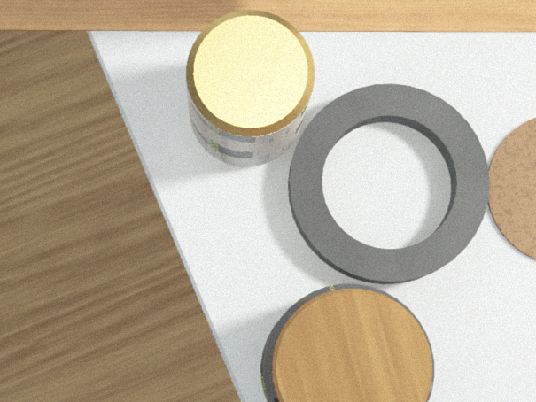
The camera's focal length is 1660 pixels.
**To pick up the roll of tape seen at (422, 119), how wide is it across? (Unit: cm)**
about 11.4 cm

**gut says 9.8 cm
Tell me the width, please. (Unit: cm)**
about 11.4 cm

